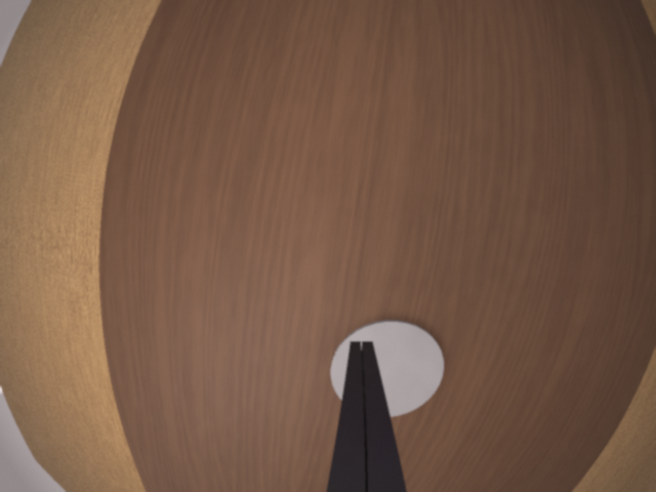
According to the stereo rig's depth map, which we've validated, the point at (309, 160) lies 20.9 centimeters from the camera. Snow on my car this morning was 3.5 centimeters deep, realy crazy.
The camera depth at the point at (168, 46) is 21.5 centimeters.
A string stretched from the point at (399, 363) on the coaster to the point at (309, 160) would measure 17.6 centimeters.
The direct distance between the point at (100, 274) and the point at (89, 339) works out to 154.2 centimeters.
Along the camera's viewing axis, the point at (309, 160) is 20.9 centimeters out.
